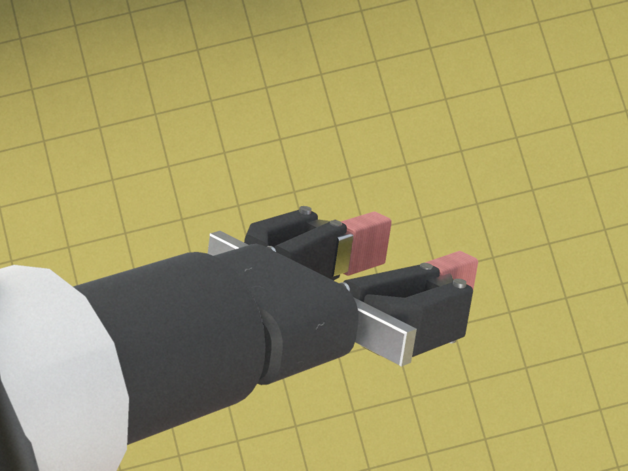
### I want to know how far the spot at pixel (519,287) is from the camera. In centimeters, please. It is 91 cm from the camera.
Depth: 91 cm.

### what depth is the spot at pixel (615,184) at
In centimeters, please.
92.5 cm from the camera.

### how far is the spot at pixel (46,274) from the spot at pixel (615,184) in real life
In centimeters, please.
41.7 cm

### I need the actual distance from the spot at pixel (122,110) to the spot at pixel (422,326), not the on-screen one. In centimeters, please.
Straight line: 32.1 cm.

